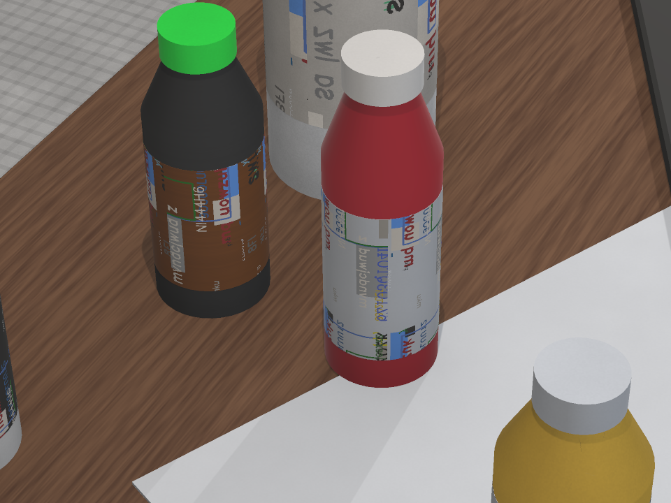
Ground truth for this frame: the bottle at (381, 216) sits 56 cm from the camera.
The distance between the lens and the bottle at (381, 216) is 56 cm.
